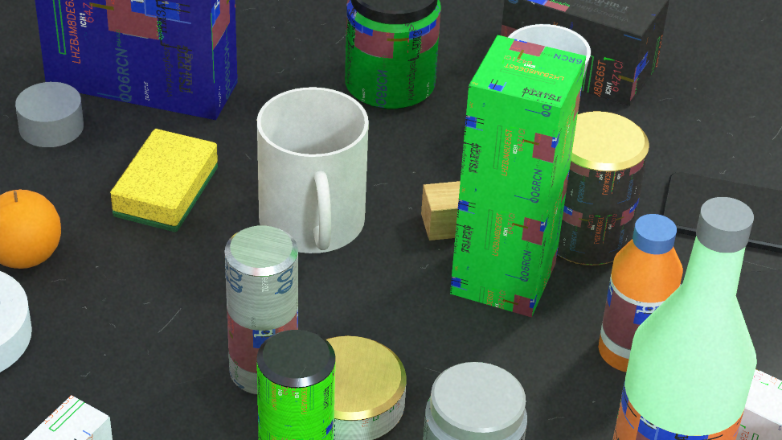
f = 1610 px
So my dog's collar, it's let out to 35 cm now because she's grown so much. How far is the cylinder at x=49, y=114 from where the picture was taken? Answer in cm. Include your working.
True size ≈ 5.7 cm
Endpoints: (17, 118), (81, 111)
Size in pixels = √((81 - 17)² + (118 - 111)²) = 64 px
Depth = focal length × true size / size in pixels = 1610 × 5.7 / 64 = 143.4 cm
